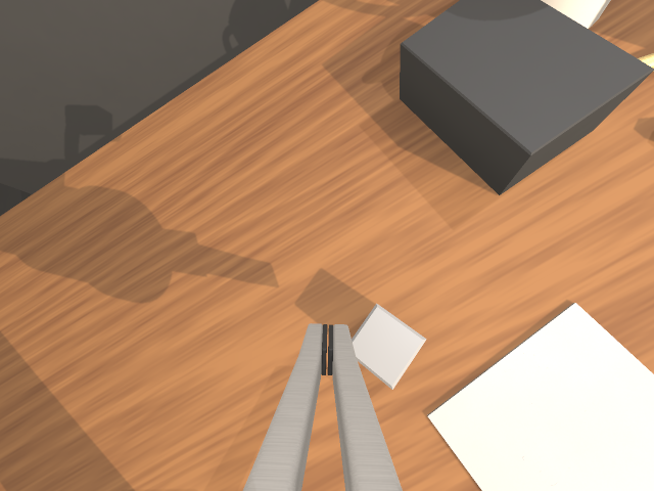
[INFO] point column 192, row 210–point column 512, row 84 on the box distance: 22cm
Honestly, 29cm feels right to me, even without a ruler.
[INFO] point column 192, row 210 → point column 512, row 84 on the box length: 22cm
